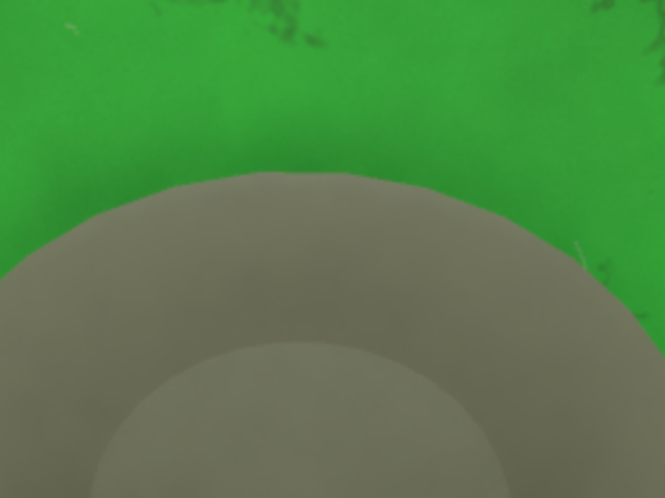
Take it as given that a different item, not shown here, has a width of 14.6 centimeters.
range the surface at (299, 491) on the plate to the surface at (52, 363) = 5.5 centimeters
